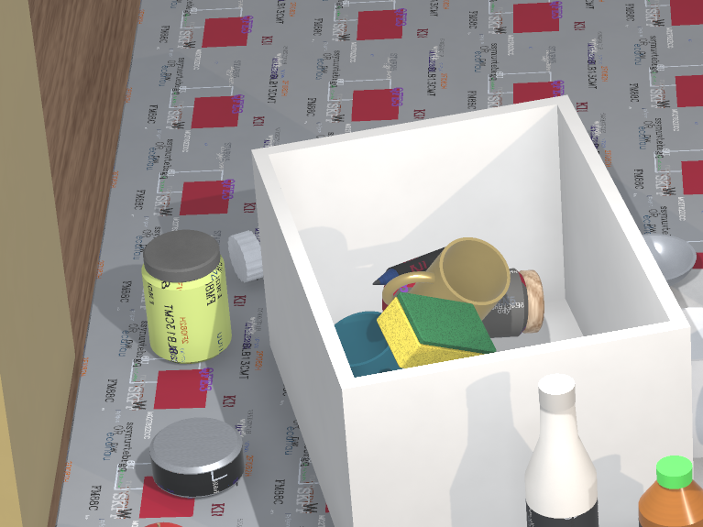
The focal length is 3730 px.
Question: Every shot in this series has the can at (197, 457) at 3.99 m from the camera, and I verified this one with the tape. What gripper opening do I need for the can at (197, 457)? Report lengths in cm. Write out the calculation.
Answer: Distance from the camera = 399.0 cm (given)
Endpoints: (151, 462), (242, 452)
Size in pixels = sqrt((242 - 151)**2 + (462 - 452)**2) = 92 px
Actual size = distance from the camera * size in pixels / focal length = 399.0 * 92 / 3730 = 9.8 cm
